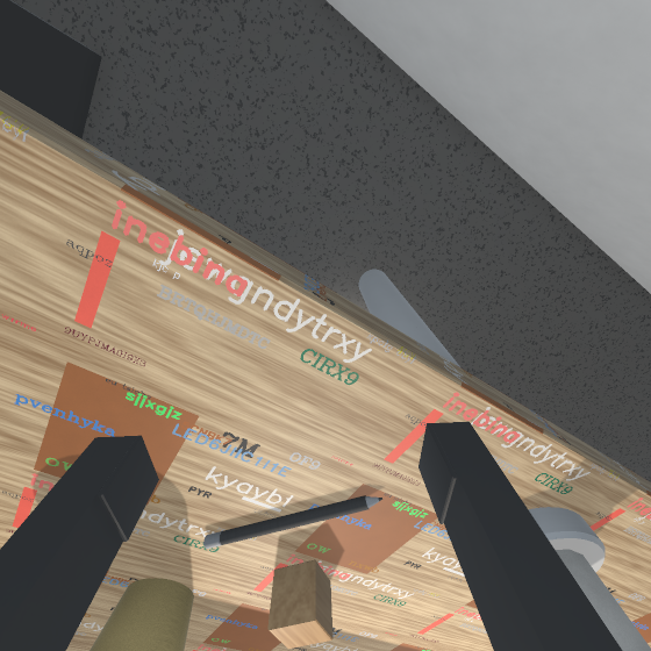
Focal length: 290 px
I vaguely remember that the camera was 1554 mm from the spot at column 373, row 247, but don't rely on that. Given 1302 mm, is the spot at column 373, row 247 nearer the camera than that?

yes

